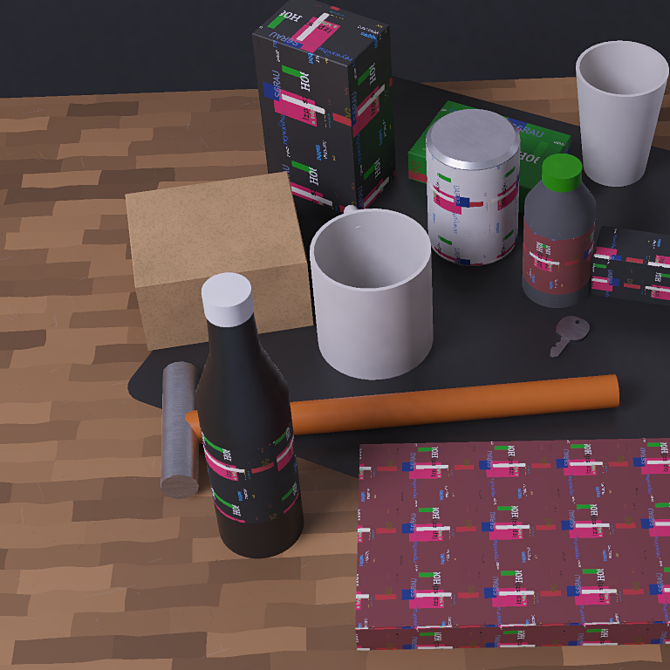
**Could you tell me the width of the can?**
72 millimetres

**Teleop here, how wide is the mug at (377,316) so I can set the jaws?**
87 millimetres

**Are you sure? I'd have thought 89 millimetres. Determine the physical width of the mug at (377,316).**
87 millimetres

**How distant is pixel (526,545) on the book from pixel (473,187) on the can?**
305 millimetres

